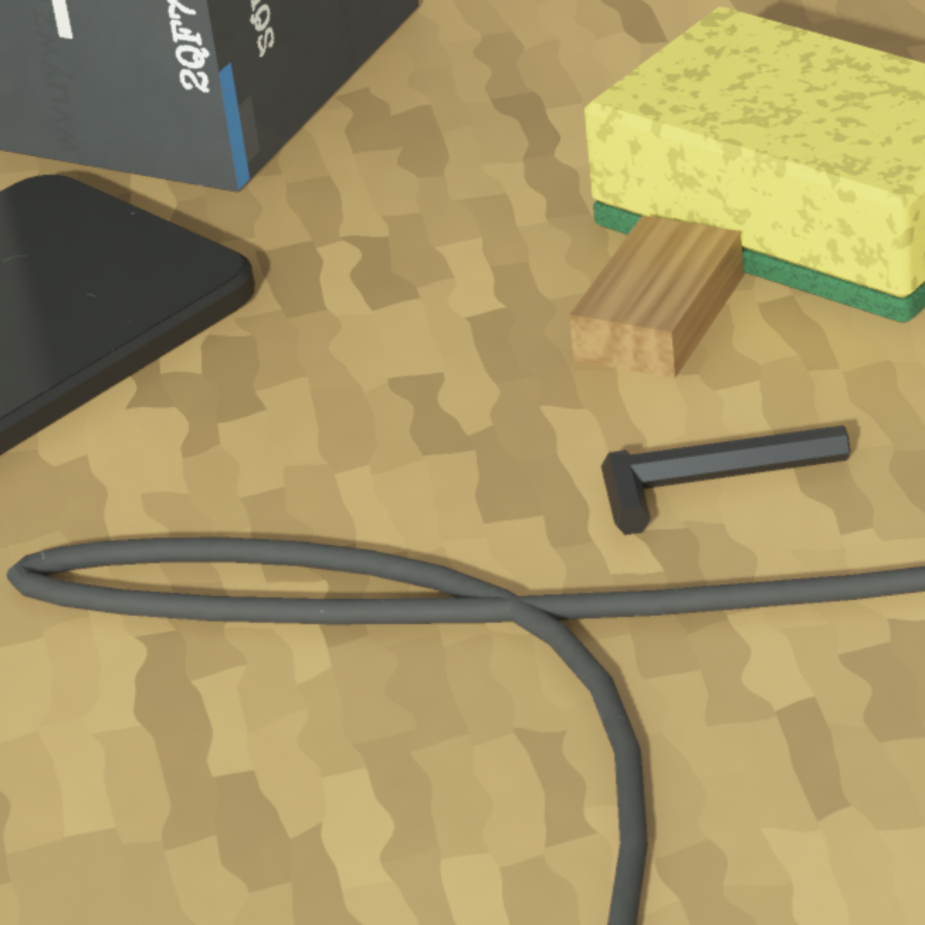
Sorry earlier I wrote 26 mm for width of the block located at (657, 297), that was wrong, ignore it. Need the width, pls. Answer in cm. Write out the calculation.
Depth ≈ 71.4 cm
Edges: (608, 263), (706, 330)
Size in pixels = √((706 − 608)² + (330 − 263)²) = 119 px
Focal length ≈ 3260 px
True size = depth × size in pixels ÷ focal length = 71.4 × 119 ÷ 3260 = 2.6 cm
